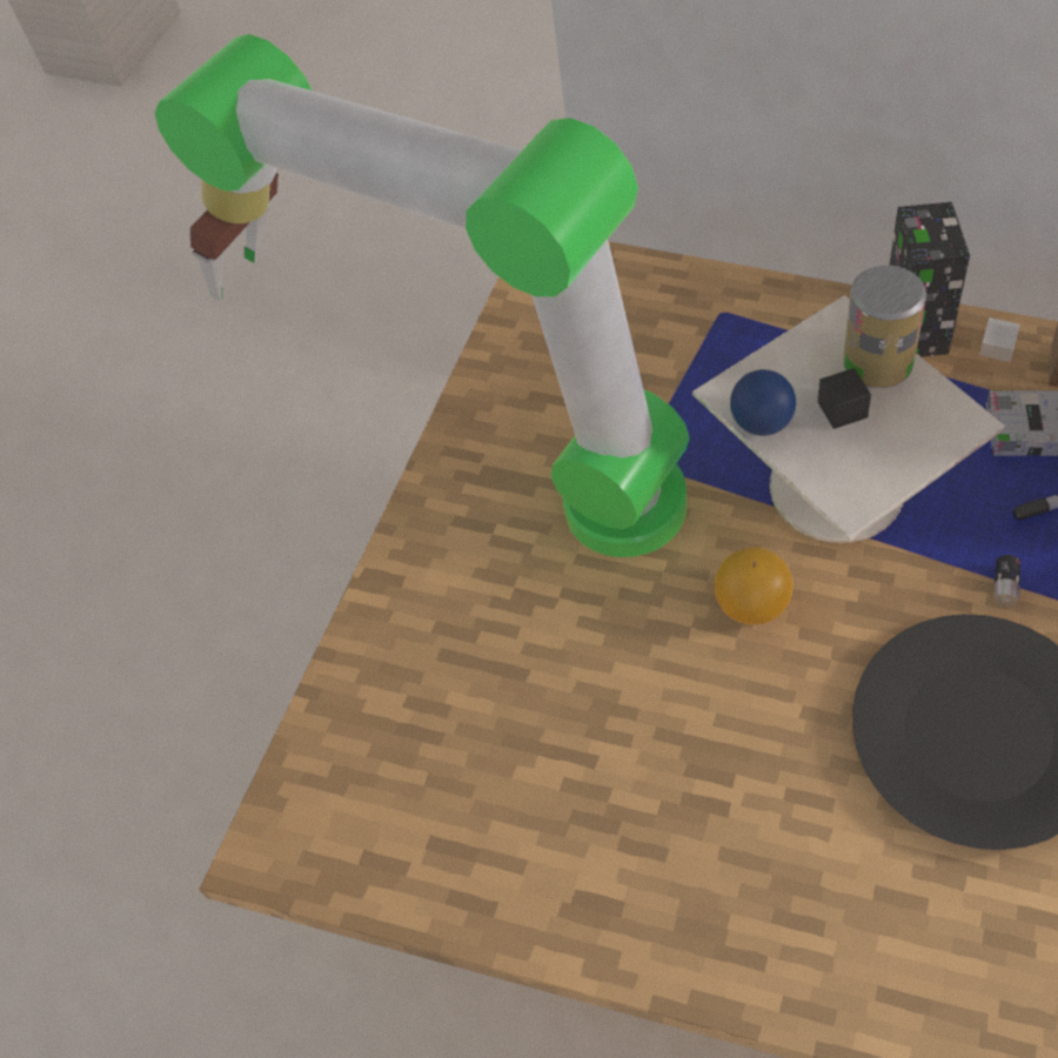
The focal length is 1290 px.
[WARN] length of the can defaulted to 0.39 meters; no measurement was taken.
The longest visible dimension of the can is 0.12 meters.
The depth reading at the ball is 1.26 meters.
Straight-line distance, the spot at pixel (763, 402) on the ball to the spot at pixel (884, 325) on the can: 0.14 meters.
